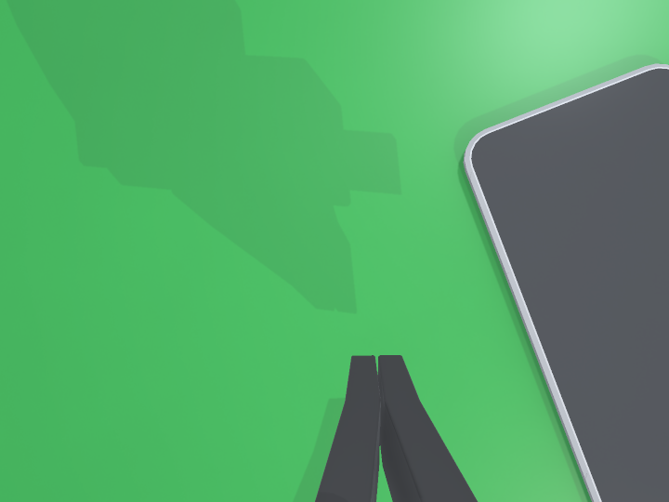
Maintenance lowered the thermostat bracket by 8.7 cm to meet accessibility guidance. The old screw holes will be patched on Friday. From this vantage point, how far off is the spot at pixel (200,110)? 19.6 cm or so.
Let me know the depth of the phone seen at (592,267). It's roughly 16.6 cm from the lens.
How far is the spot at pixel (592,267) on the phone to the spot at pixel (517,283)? 2.3 cm
